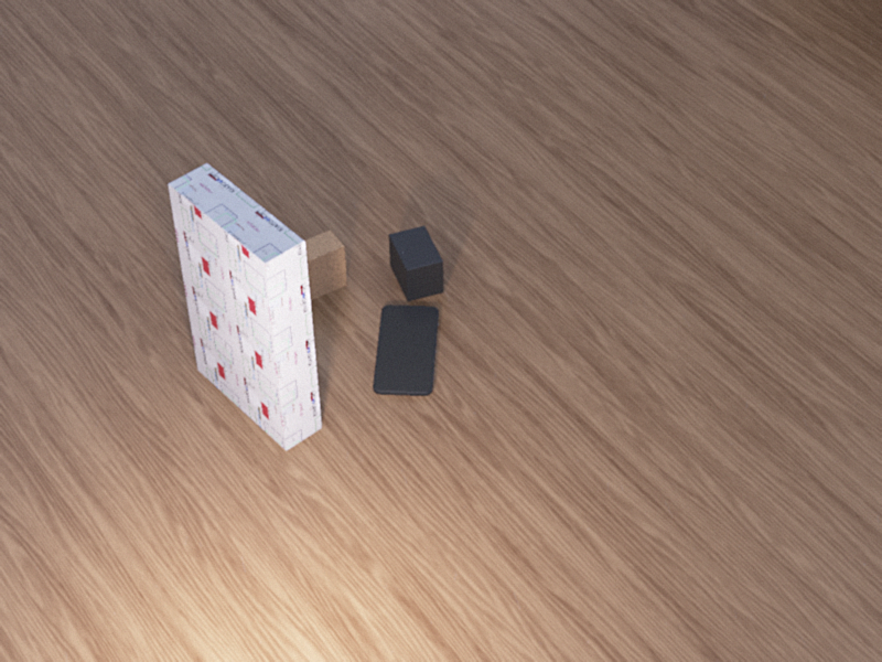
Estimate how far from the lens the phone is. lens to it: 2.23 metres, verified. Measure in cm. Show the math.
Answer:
Depth = 223.0 cm (as stated)
So the depth is 223.0 cm.
